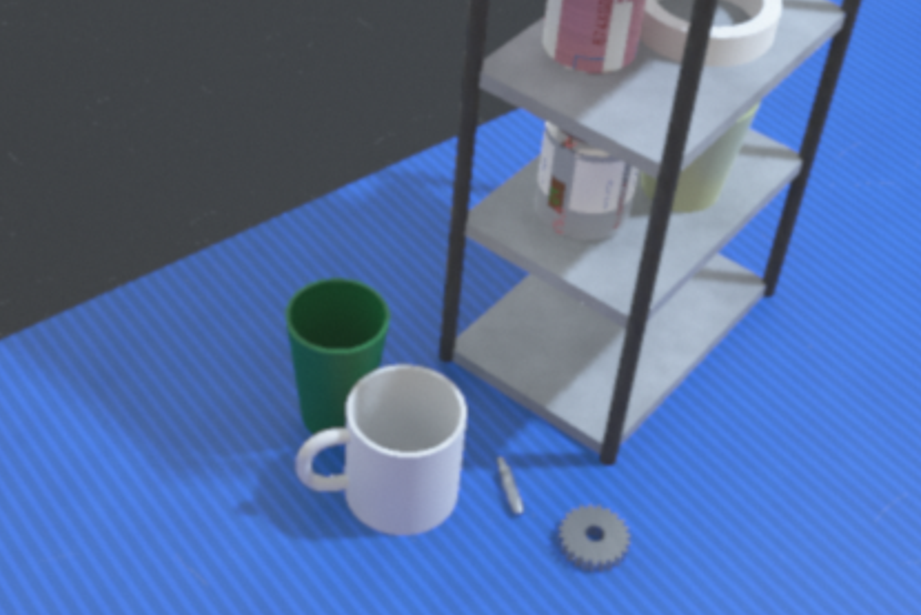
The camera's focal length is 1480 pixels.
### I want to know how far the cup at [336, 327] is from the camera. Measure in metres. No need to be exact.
1.1

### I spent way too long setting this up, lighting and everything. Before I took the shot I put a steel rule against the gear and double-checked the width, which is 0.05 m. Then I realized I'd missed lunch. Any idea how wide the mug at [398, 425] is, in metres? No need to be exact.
0.09

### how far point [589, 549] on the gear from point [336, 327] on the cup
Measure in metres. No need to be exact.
0.25

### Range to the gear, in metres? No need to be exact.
1.05

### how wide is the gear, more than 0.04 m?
yep

